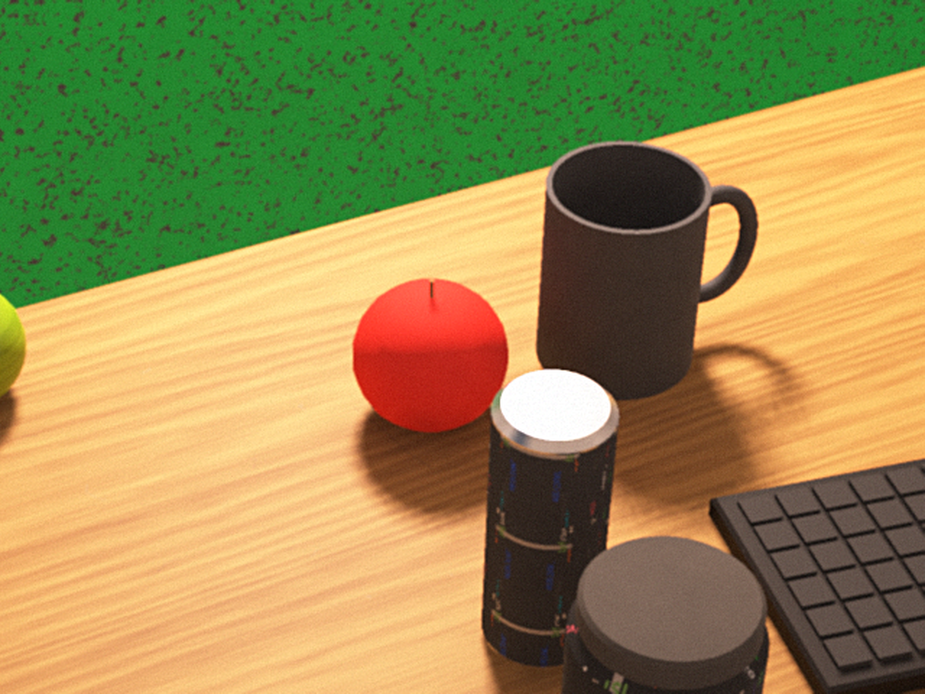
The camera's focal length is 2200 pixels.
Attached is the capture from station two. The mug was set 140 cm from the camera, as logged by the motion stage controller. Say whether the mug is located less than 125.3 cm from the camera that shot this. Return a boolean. false
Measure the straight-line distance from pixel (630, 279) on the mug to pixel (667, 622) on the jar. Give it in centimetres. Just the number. 37.4
